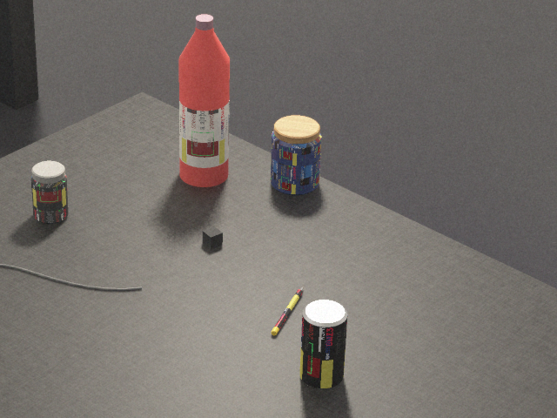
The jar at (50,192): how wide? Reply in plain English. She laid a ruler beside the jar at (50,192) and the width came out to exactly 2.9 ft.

Roughly 0.2 ft. The 2.9 ft figure must have the wrong number or unit.

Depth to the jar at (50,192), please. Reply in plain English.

8.8 ft.

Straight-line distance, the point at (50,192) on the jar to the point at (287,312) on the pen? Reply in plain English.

I'd say 1.6 ft.

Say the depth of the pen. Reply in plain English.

About 8.2 ft.

